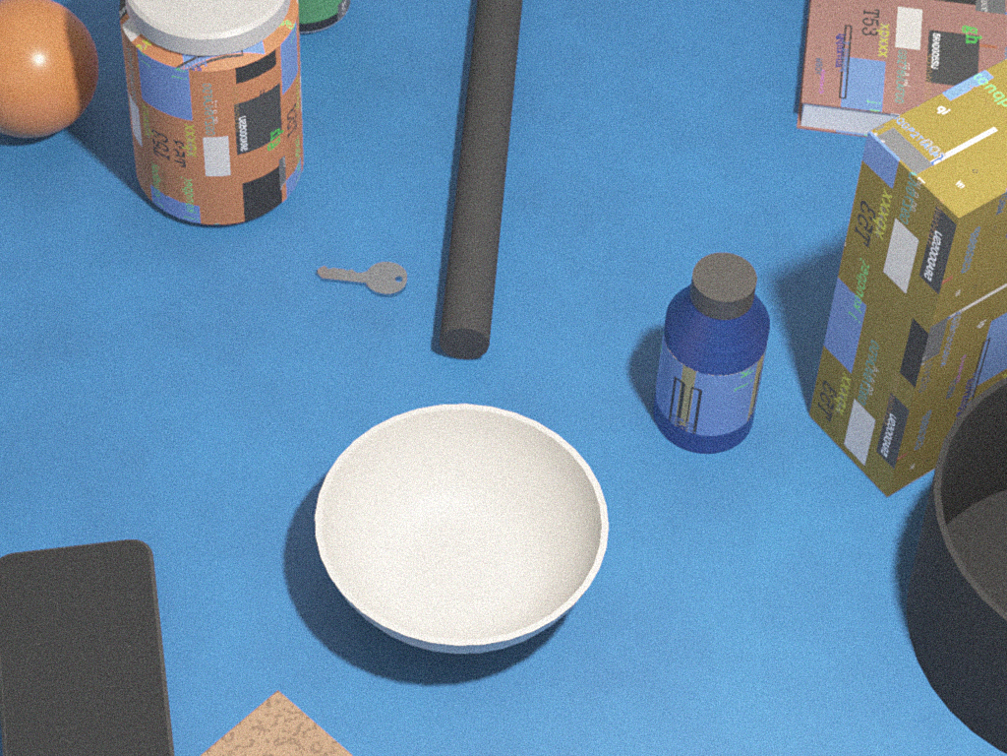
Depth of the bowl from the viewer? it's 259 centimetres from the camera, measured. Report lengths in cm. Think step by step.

Distance: about 259.0 cm, as given
No estimate is needed, so the answer is 259.0 cm.
